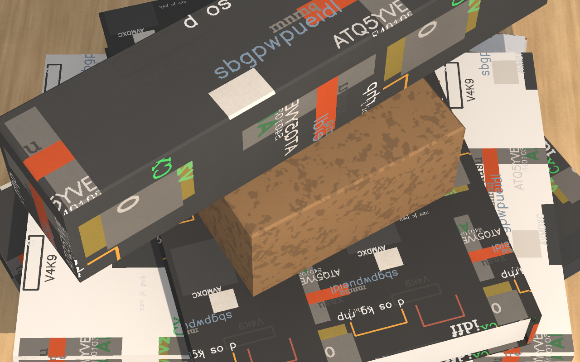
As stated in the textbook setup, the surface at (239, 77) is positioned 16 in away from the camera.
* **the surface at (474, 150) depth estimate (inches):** 20.5
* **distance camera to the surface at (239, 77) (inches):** 16
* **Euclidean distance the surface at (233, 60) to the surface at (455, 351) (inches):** 5.3
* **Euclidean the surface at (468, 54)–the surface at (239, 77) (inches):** 6.5
